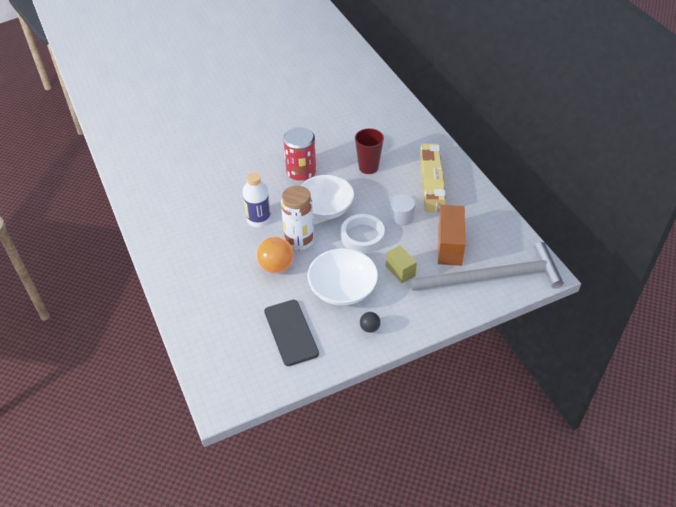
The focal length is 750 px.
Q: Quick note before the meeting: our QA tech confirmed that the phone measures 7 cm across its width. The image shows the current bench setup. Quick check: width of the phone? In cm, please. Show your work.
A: True span = 7.0 cm (given)
Answer: 7.0 cm
